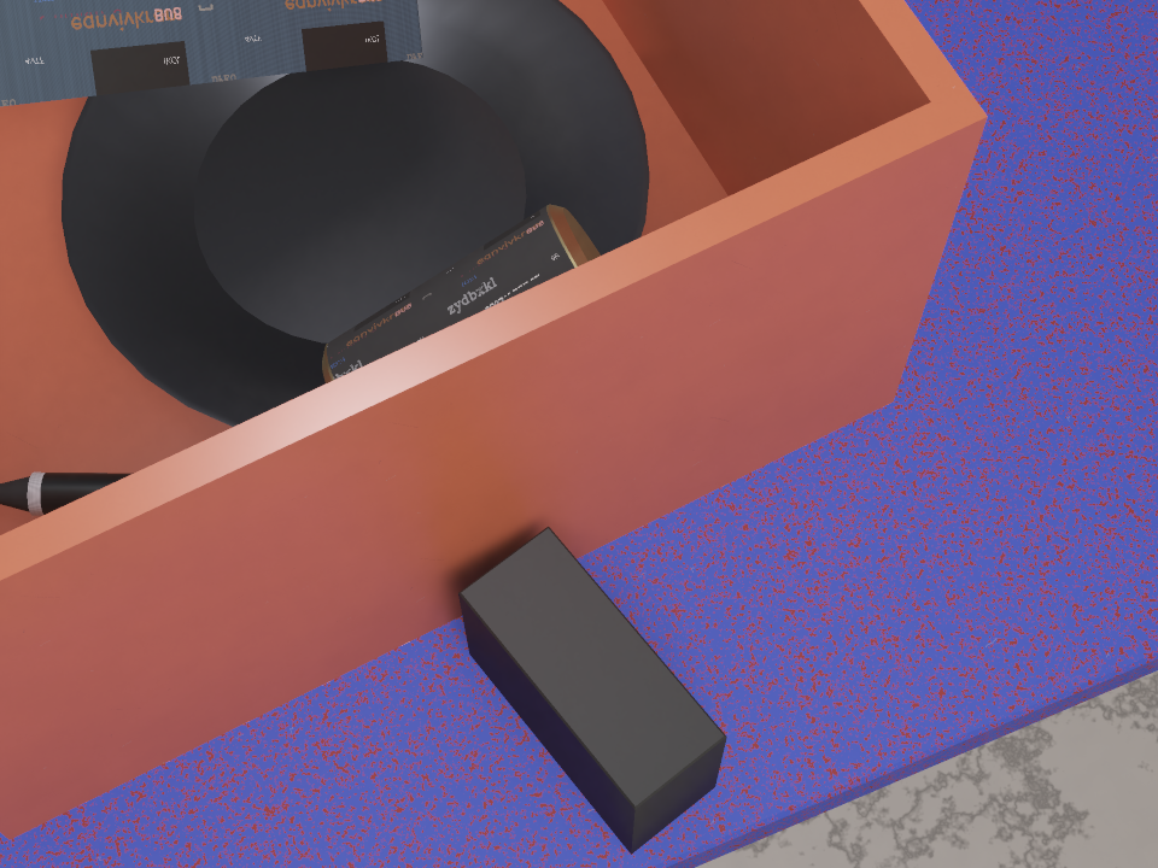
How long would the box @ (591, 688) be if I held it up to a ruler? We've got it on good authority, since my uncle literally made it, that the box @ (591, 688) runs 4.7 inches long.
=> 4.7 inches.
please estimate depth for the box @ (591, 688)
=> The camera is 28.3 inches from the box @ (591, 688).
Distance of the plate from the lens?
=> 34.8 inches.
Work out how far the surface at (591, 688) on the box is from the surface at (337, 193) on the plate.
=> 11.1 inches
